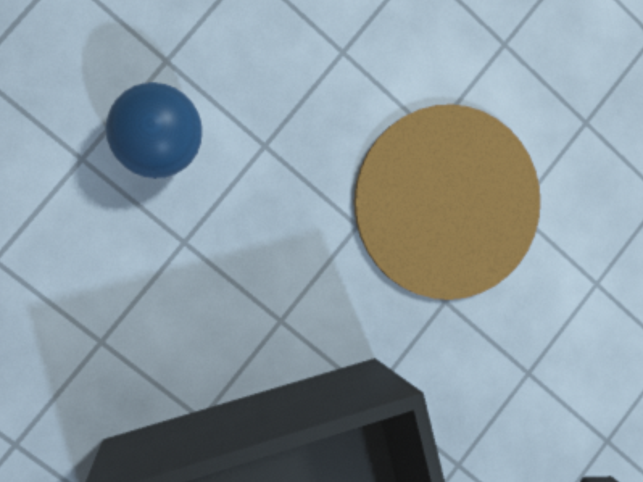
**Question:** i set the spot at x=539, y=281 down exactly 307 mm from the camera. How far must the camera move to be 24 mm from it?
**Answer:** 283 mm.

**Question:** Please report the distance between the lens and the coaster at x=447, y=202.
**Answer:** Around 291 mm.

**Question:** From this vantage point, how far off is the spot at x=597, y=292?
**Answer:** Around 314 mm.

